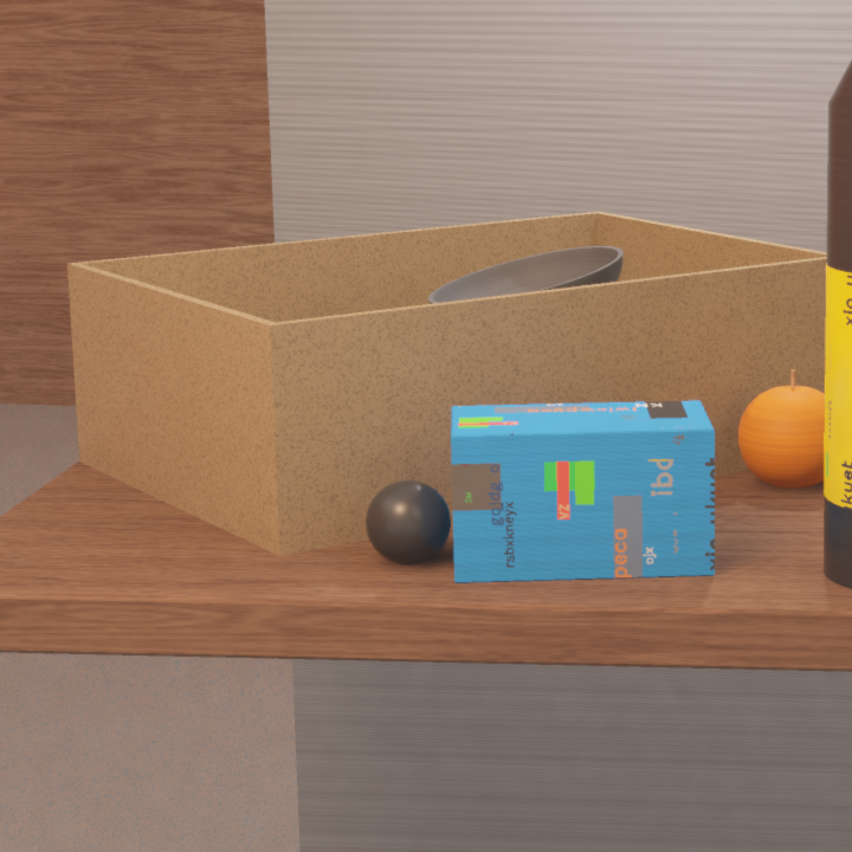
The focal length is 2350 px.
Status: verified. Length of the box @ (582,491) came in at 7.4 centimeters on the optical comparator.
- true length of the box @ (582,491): 7.4 centimeters
